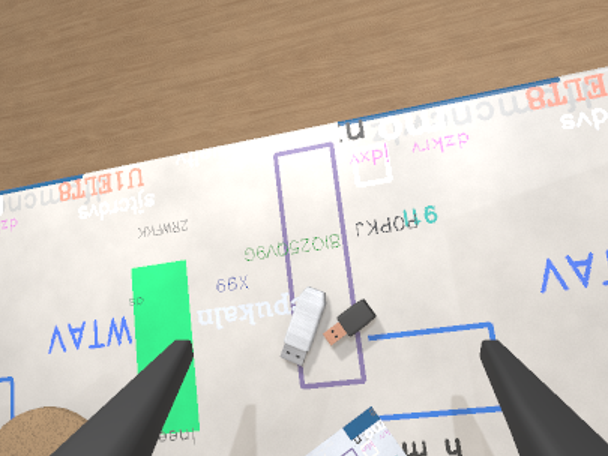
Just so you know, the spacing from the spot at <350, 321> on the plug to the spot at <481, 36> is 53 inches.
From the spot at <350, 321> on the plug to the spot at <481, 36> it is 53 inches.
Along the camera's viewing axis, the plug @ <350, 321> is 12 inches out.
